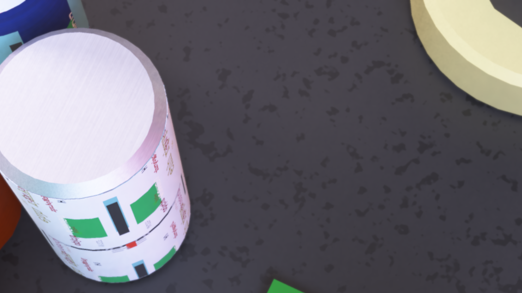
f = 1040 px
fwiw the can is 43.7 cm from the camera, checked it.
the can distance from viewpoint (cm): 43.7
